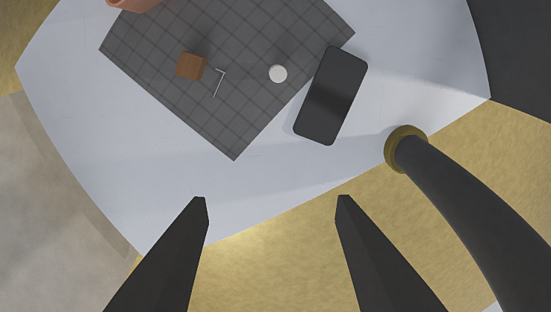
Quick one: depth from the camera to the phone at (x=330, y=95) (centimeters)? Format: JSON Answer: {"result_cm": 37.2}
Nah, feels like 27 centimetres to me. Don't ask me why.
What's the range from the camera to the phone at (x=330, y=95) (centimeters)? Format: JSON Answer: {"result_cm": 37.2}
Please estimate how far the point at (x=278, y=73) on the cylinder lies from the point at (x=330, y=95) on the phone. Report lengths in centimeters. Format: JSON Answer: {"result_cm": 9.4}
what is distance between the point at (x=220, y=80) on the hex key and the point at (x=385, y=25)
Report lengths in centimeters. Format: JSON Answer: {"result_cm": 28}
